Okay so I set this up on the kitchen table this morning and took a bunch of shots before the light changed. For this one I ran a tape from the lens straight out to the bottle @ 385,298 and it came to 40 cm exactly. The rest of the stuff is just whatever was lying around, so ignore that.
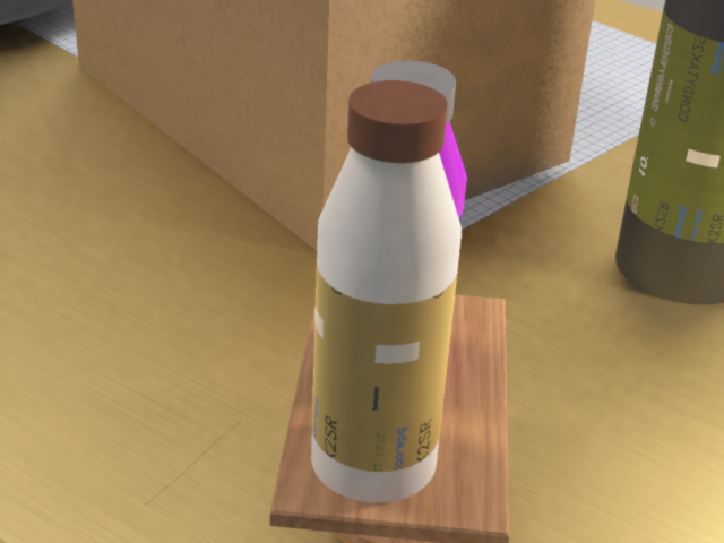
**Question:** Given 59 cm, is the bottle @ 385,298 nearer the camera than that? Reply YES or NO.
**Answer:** YES

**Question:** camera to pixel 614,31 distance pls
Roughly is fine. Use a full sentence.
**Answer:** The z-distance from the camera to pixel 614,31 is 104 cm.

